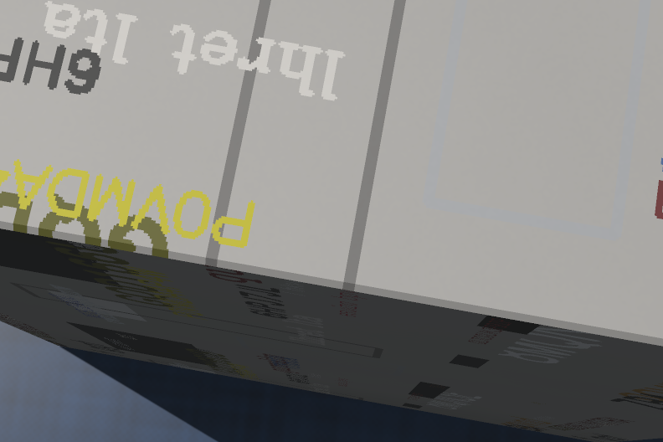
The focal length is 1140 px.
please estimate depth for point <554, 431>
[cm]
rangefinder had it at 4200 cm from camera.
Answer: Roughly 33.7 cm. The 4200 cm figure must have the wrong number or unit.
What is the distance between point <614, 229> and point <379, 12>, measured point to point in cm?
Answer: Around 4.1 cm.
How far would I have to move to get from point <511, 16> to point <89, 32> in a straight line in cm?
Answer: Around 5.4 cm.
